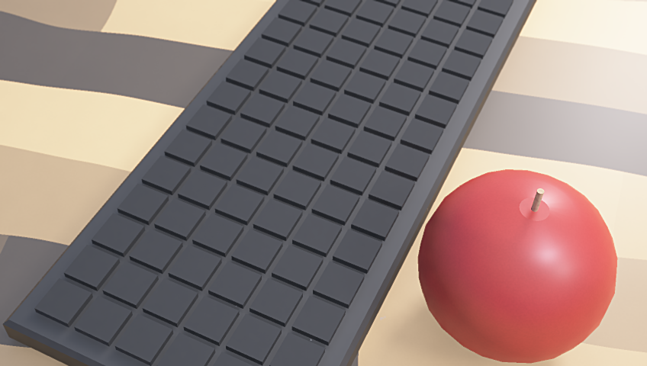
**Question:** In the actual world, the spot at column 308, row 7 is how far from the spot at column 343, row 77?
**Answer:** roughly 59 millimeters

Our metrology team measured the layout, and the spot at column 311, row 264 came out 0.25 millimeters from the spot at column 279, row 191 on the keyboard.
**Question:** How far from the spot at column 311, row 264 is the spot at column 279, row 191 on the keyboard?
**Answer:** I think there's been a mix-up: it looks like 42 millimeters, not 0.25 millimeters.

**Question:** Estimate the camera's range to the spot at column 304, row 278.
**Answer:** roughly 348 millimeters

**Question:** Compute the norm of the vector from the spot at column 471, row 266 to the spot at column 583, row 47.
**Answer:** roughly 222 millimeters

